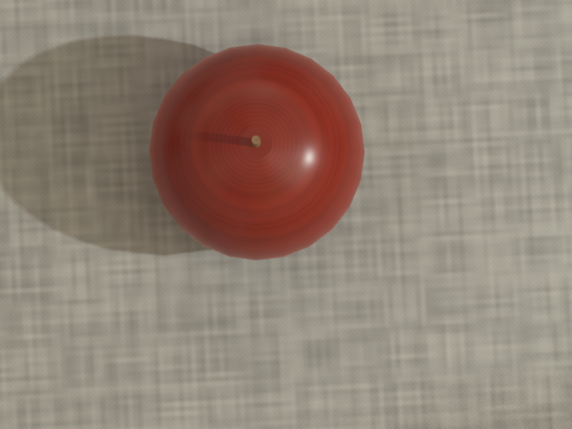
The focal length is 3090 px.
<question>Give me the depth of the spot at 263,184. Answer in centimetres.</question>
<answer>89.2</answer>
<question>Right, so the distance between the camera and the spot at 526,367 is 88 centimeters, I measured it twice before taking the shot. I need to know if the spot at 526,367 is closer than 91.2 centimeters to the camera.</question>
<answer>Yes</answer>
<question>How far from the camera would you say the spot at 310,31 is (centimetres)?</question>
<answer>88.7</answer>
